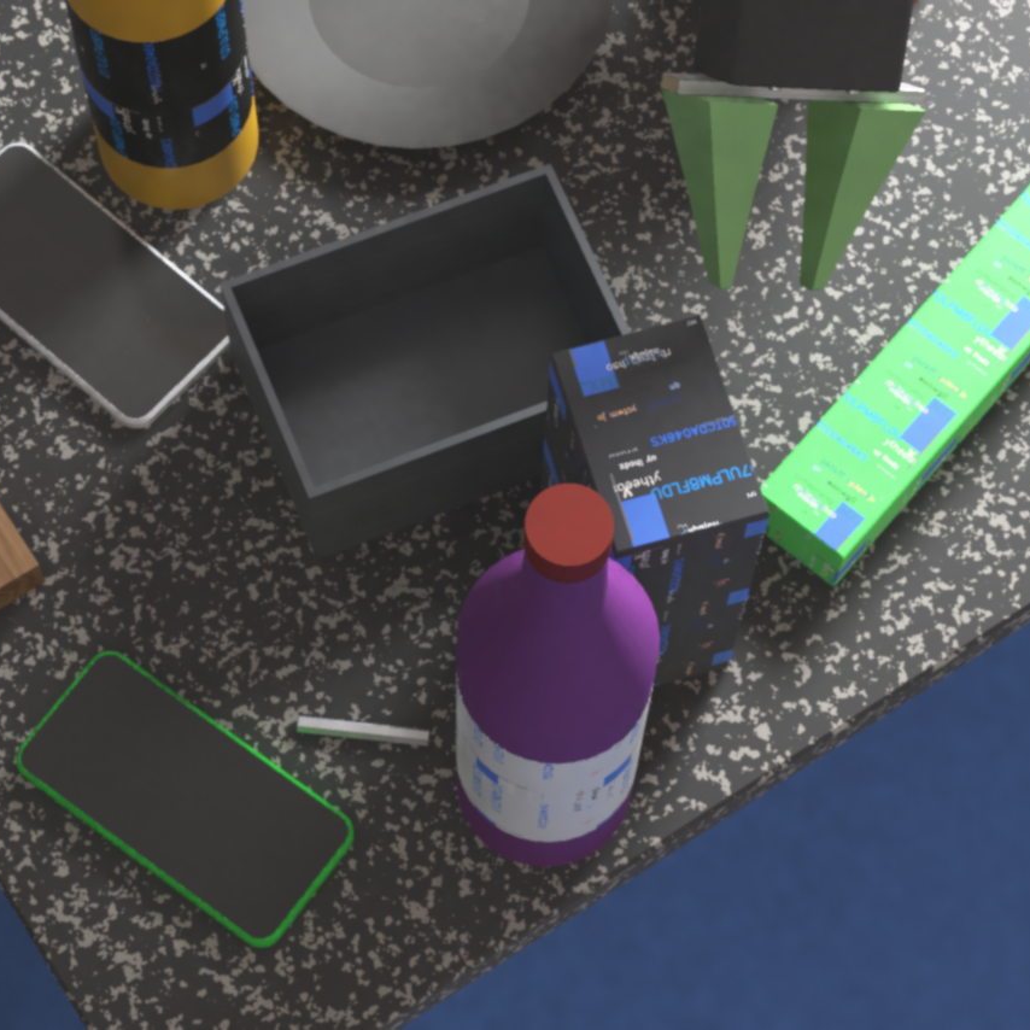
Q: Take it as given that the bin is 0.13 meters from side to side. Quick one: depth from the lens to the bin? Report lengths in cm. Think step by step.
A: Physical size = 13.0 cm, as given
Edges: (260, 424), (610, 293)
Size in the image = sqrt((610 - 260)^2 + (424 - 293)^2) = 374 px
Focal length: about 2890 px
Depth = focal length * physical size / size in the image = 2890 * 13.0 / 374 = 100.5 cm
